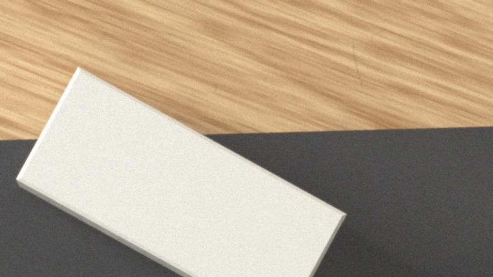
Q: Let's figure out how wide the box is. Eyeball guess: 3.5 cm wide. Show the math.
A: Distance ≈ 75.3 cm
Opposite edges: (148, 257), (212, 140)
Span in pixels = √((212 - 148)² + (257 - 140)²) = 133 px
Focal length ≈ 3340 px
Physical span = distance × span in pixels / focal length = 75.3 × 133 / 3340 = 3.0 cm
